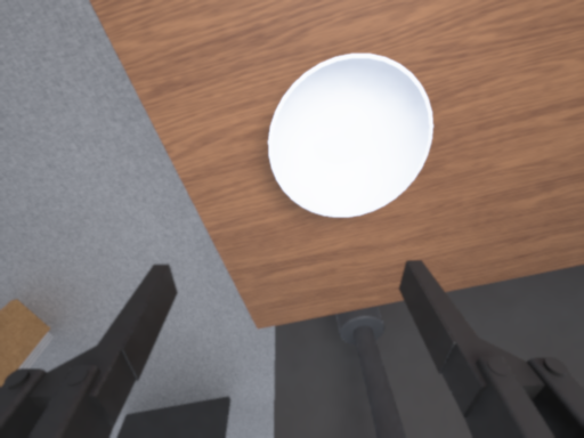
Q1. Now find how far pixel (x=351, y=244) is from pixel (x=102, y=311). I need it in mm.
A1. 1634 millimetres.

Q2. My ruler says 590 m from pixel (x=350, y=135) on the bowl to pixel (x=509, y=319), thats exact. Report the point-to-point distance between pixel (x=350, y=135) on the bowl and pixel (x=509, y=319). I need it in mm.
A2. It looks closer to 586 millimetres, so I'd double-check that 590 m.

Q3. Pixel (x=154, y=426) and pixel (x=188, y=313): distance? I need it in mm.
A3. 1137 millimetres.

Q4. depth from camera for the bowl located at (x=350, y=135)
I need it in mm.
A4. 362 millimetres.

